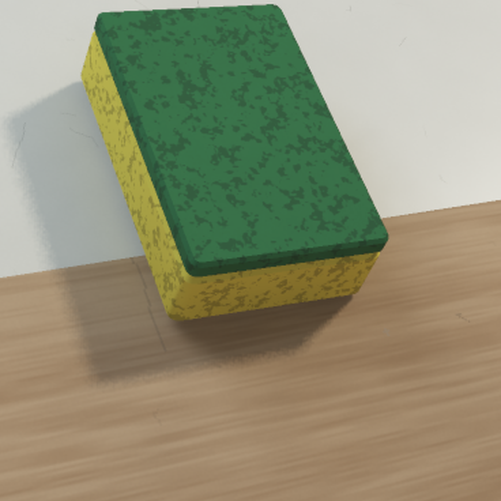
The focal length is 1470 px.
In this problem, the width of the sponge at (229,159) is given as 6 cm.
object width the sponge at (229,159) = 6 cm.
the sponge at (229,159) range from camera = 38 cm.
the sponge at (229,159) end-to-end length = 9 cm.
